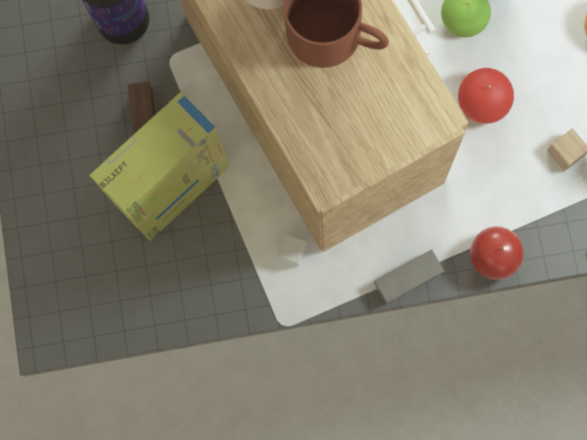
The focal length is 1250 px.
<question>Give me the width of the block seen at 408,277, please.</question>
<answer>0.04m</answer>
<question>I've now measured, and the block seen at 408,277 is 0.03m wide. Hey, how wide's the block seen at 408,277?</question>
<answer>0.03m</answer>
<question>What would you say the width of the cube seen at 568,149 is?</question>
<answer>0.04m</answer>
